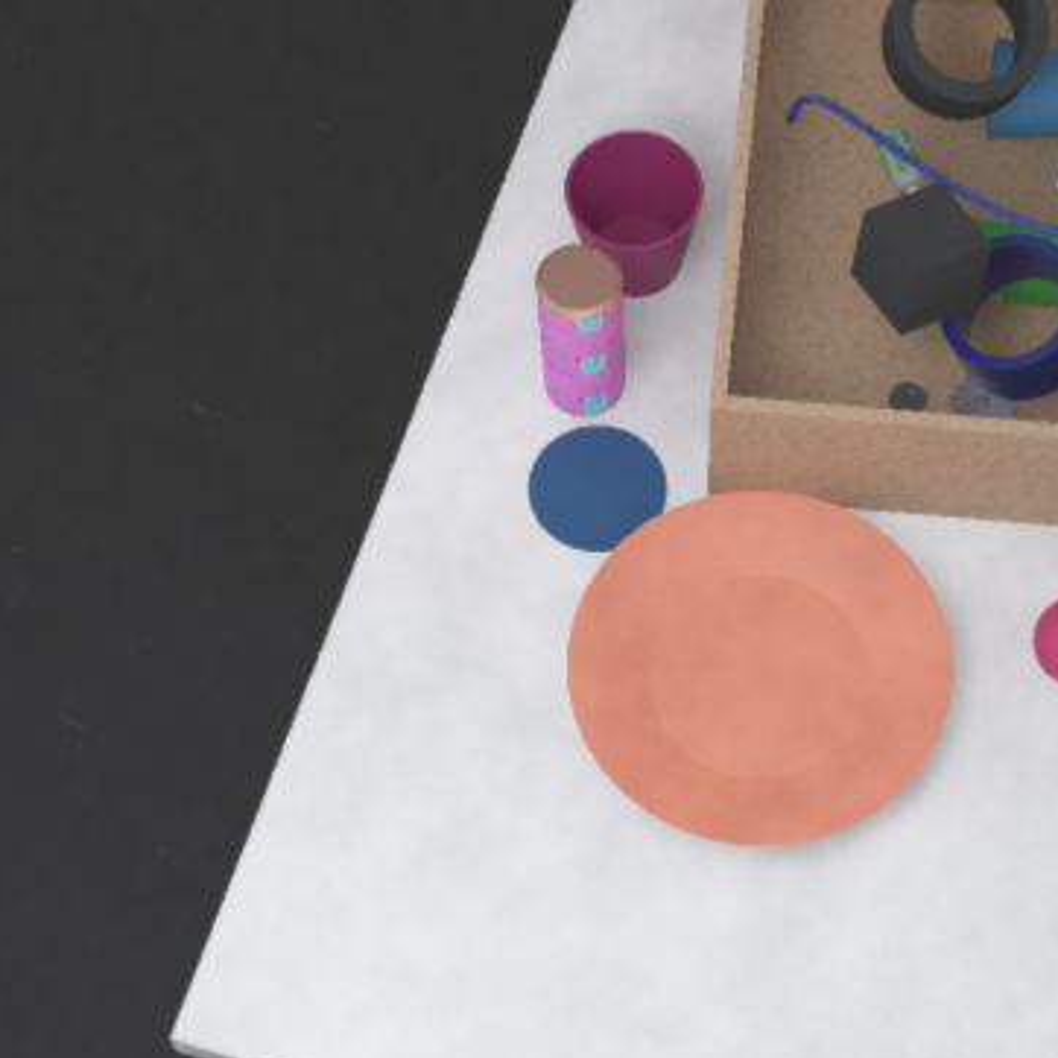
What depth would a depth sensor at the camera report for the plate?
Depth: 187 cm.
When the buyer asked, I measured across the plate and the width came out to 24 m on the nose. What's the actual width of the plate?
About 24 cm, going by the photo. Is 24 m a typo?
